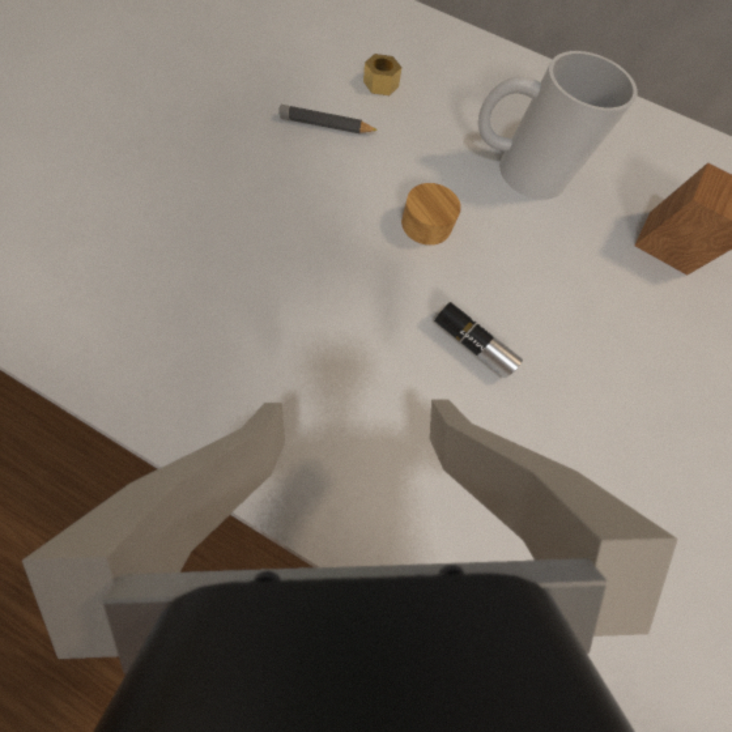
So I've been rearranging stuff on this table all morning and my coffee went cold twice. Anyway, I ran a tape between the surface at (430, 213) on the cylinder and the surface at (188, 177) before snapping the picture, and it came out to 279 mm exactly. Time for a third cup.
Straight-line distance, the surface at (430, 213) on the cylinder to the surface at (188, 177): 279 mm.
